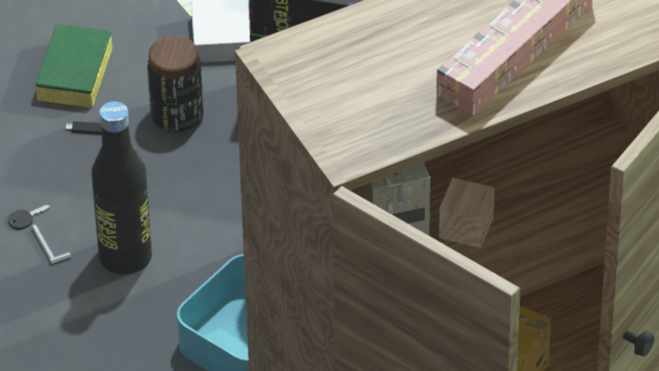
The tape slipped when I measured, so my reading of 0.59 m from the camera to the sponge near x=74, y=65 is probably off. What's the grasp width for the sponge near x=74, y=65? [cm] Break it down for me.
Distance from the camera: about 422.5 cm
Edge pixels: (45, 56), (102, 75)
Size in pixels = sqrt((102 - 45)^2 + (75 - 56)^2) = 60 px
Focal length: about 3600 px
Actual size = distance from the camera * size in pixels / focal length = 422.5 * 60 / 3600 = 7.0 cm
